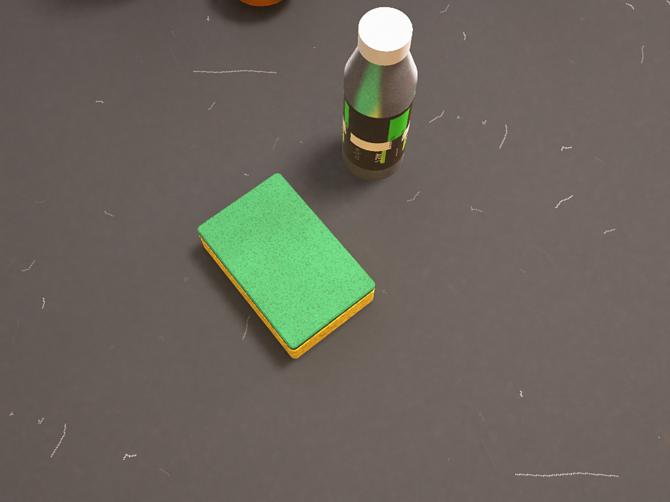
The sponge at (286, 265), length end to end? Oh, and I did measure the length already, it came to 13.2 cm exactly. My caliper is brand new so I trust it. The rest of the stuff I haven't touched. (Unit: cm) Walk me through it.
True span ≈ 13.2 cm (from the question)
There's nothing to calculate: the length is 13.2 cm.
